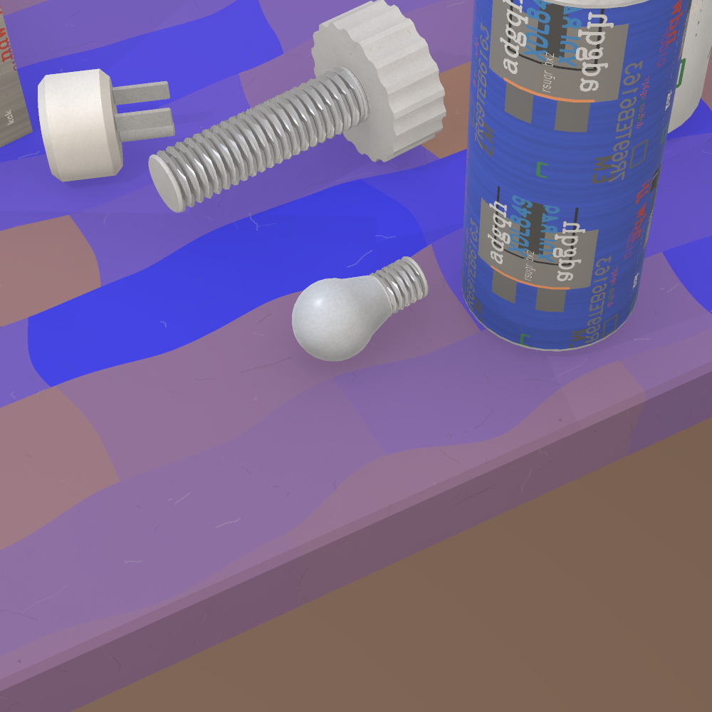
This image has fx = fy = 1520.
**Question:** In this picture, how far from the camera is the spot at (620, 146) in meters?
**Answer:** Estimated at 0.383 m.

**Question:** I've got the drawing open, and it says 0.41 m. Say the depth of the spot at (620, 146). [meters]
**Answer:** You said it's 0.41 m.

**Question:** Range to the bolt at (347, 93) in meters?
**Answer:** That's 0.511 m.

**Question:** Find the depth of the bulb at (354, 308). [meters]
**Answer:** The depth is 0.464 m.

